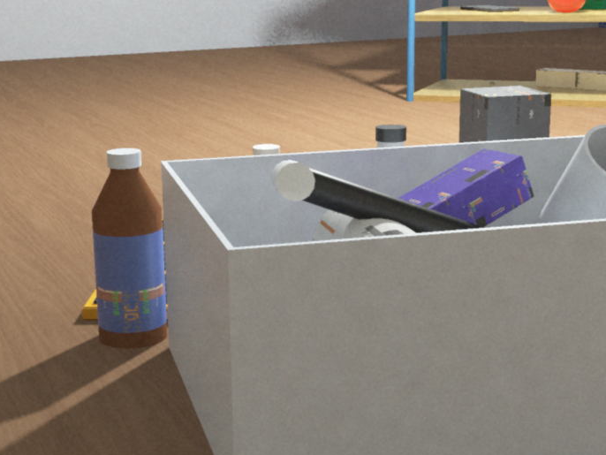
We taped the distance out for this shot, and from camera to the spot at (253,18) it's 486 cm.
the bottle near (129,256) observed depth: 116 cm
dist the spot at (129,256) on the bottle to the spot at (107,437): 25 cm
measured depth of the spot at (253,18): 486 cm
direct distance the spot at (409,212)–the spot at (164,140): 158 cm
